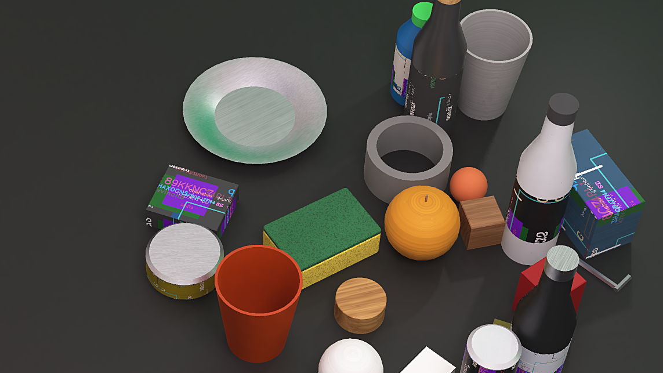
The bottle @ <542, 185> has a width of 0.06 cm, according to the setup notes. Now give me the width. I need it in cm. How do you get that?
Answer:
0.06 cm can't be right, so I'll go by the picture.
Depth ≈ 163.3 cm
Edge pixels: (516, 171), (572, 185)
Span in the image = sqrt((572 - 516)^2 + (185 - 171)^2) = 58 px
Focal length ≈ 1560 px
True span = depth * span in the image / focal length = 163.3 * 58 / 1560 = 6.1 cm
